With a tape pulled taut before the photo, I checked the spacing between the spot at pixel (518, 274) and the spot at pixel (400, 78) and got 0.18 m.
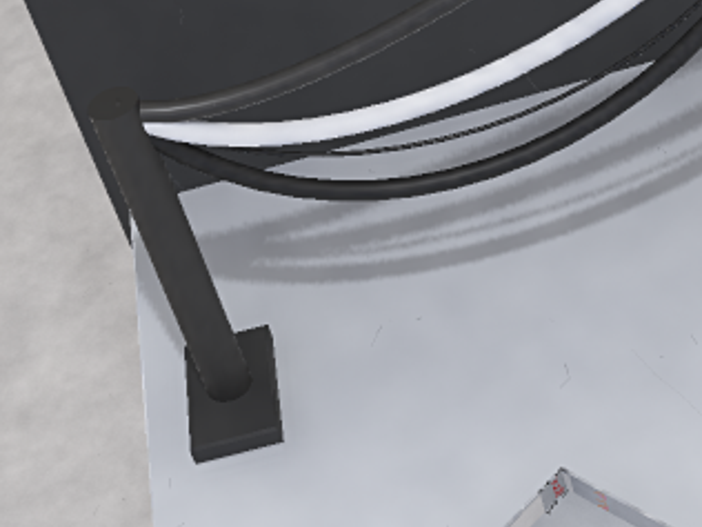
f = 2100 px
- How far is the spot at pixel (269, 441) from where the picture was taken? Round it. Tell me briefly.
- It's 1.25 m away.
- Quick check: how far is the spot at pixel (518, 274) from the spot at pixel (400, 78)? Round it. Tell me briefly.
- Based on your figure, 0.18 m.
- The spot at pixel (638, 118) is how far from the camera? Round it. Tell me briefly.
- Depth: 1.39 m.
